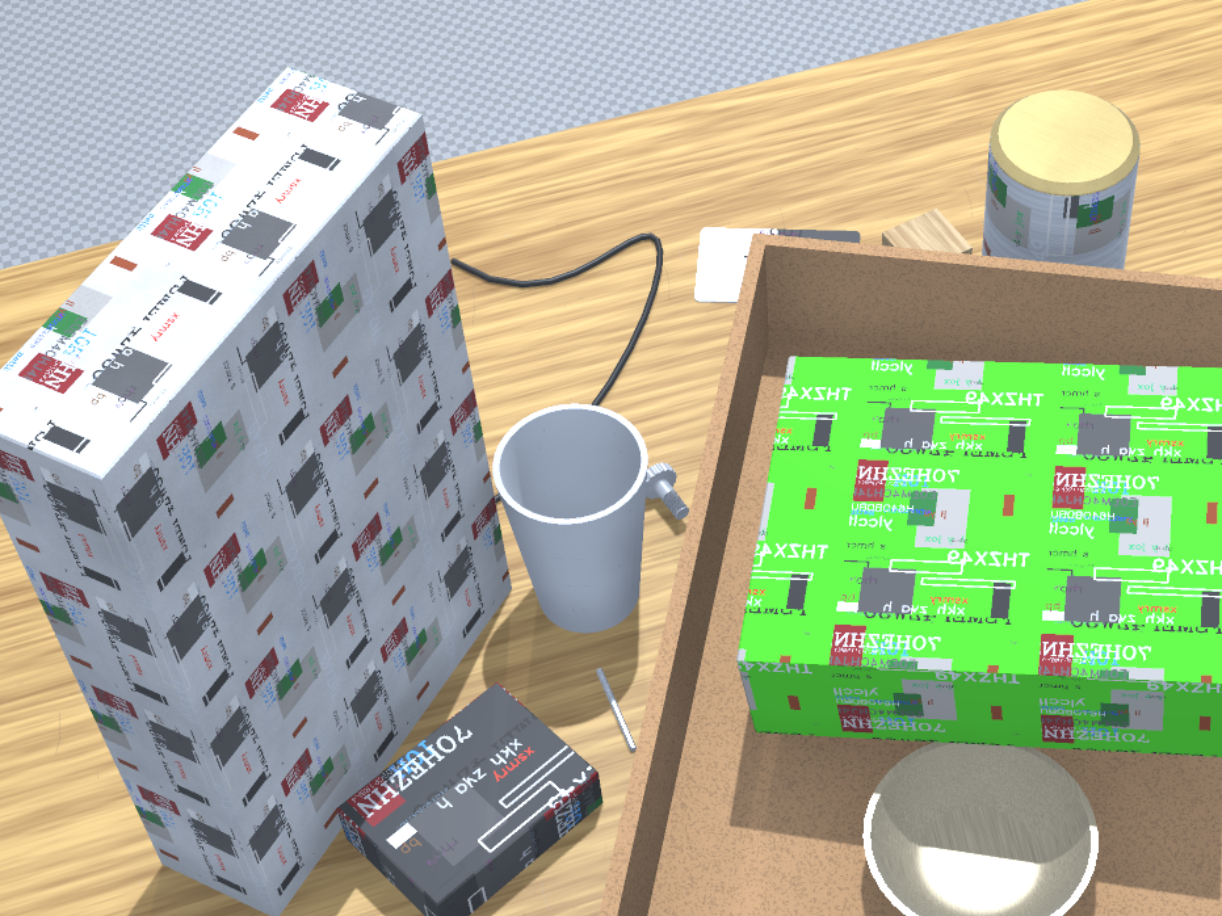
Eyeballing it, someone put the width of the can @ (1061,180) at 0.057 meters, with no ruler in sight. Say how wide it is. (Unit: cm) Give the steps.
Depth ≈ 113.5 cm
Endpoints: (988, 169), (1134, 183)
Size in pixels = √((1134 - 988)² + (183 - 169)²) = 147 px
Focal length ≈ 2320 px
Actual size = depth · size in pixels / focal length = 113.5 · 147 / 2320 = 7.2 cm
